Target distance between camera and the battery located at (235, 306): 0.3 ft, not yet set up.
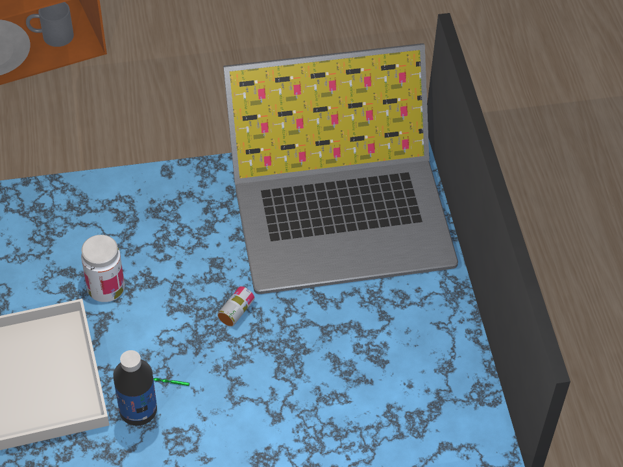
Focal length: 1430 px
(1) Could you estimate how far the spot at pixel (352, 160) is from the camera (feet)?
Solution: 8.2
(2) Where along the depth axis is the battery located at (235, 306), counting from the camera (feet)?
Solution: 7.6
